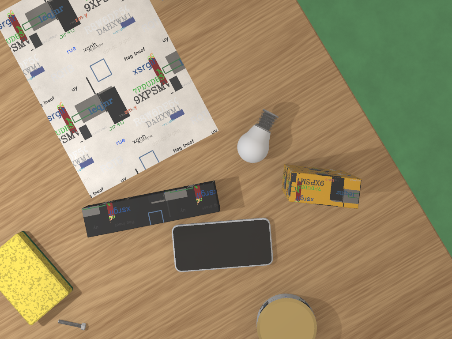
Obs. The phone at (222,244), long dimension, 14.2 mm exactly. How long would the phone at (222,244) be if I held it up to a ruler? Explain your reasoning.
14.2 mm can't be right, so I'll go by the picture.
Distance ≈ 100.2 cm
Edge pixels: (173, 248), (271, 240)
Size in pixels = √((271 − 173)² + (248 − 240)²) = 98 px
Focal length ≈ 690 px
Actual size = distance × size in pixels ÷ focal length = 100.2 × 98 ÷ 690 = 14.2 cm
